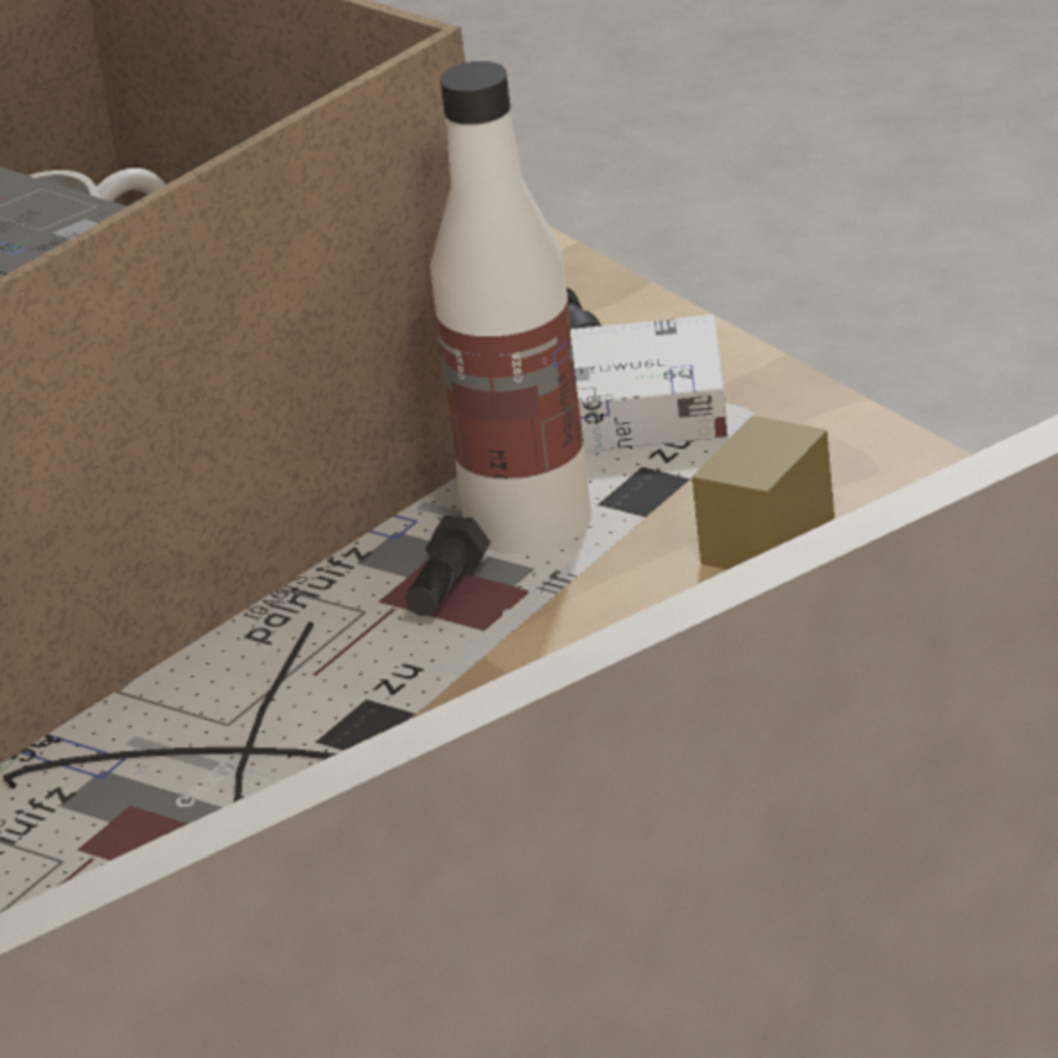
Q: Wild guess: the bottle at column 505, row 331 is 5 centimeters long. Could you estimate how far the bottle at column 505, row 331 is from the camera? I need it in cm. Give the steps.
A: True size ≈ 23.7 cm
Endpoints: (472, 61), (531, 551)
Apparent size = √((531 − 472)² + (551 − 61)²) = 494 px
Focal length ≈ 5320 px
Distance = focal length × true size / apparent size = 5320 × 23.7 / 494 = 255.2 cm
